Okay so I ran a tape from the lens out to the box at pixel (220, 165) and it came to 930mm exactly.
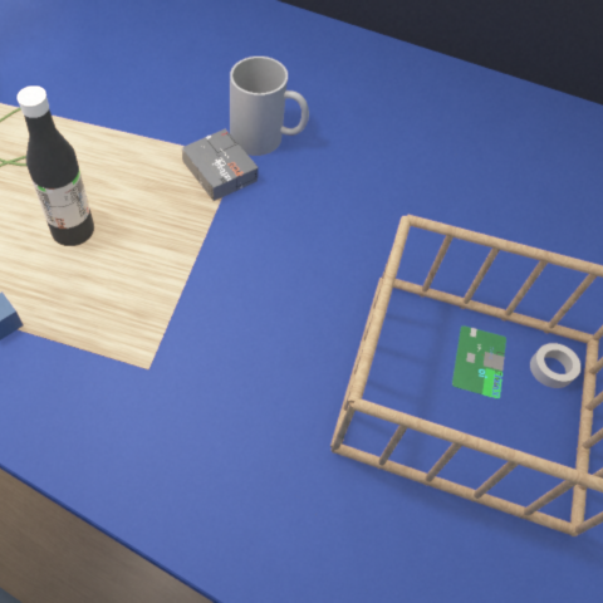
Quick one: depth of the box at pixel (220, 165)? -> 930mm
